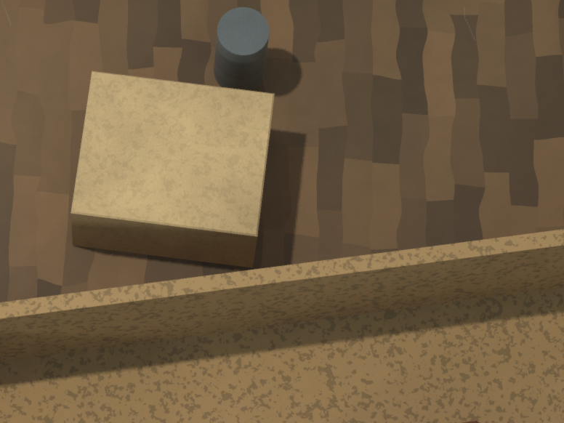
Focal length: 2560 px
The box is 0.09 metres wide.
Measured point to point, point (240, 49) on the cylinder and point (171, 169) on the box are 0.07 metres apart.
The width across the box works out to 0.09 metres.
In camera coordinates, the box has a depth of 1.24 metres.
